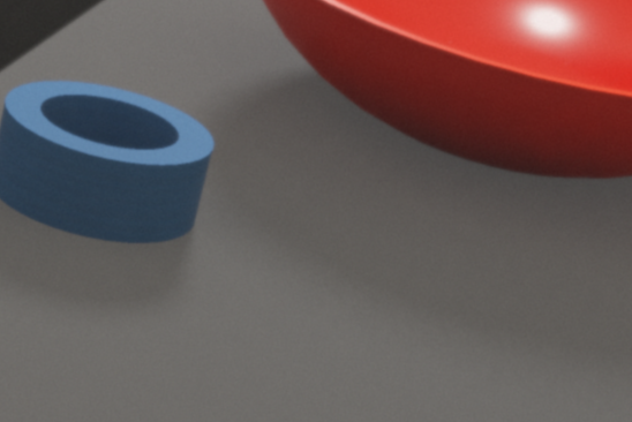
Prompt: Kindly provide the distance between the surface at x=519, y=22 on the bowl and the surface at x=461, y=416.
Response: Around 25.7 centimeters.

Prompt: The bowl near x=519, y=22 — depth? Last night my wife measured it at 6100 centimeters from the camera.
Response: That 6100 centimeters doesn't fit this picture. I'd estimate 77.6 centimeters.

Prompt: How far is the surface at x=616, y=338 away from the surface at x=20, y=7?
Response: About 34.9 centimeters apart.

